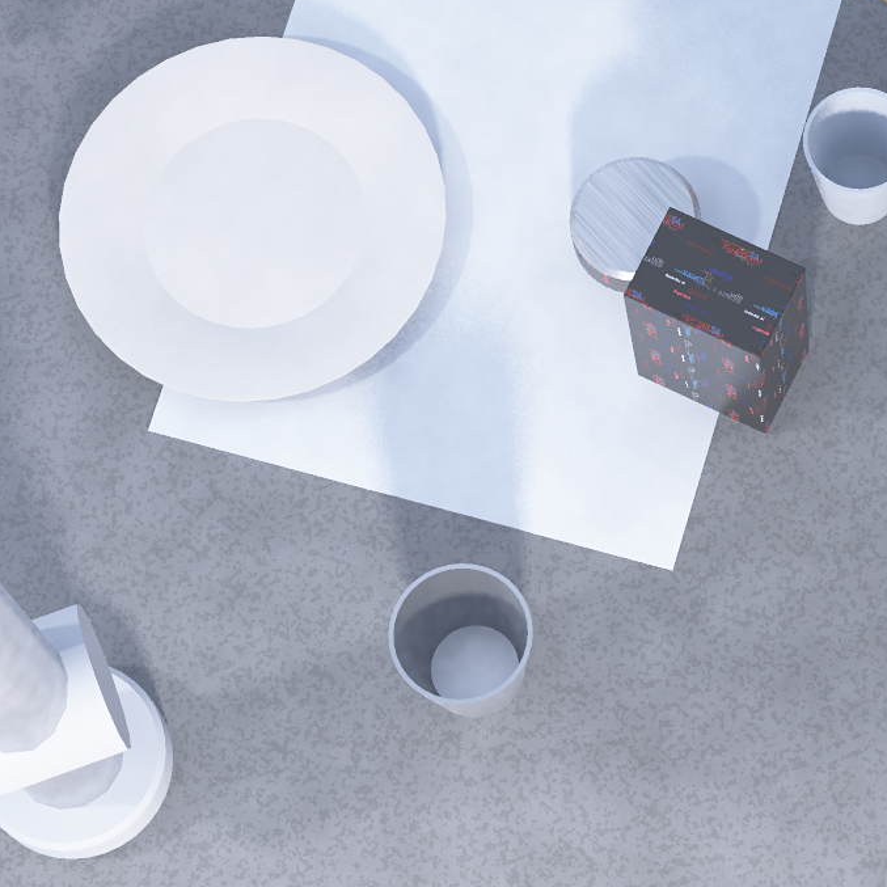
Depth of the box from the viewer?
approx. 2.33 m
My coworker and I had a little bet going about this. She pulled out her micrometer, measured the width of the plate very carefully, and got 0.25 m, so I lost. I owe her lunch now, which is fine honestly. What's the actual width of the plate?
0.25 m
